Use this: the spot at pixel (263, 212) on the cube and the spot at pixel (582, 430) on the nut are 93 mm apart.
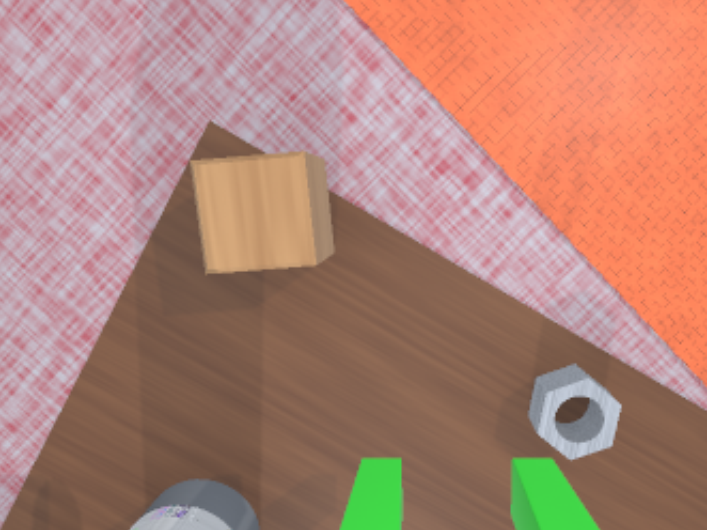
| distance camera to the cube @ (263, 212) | 95 mm. |
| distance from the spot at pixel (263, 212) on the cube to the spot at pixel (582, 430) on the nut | 93 mm. |
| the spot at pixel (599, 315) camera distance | 111 mm. |
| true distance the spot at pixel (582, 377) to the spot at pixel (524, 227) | 39 mm. |
